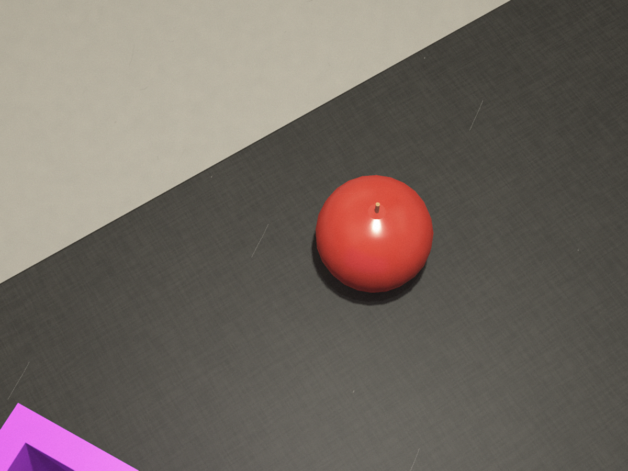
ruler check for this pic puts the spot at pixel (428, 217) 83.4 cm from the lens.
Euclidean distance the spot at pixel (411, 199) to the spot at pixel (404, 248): 4.4 cm
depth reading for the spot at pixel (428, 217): 83.4 cm
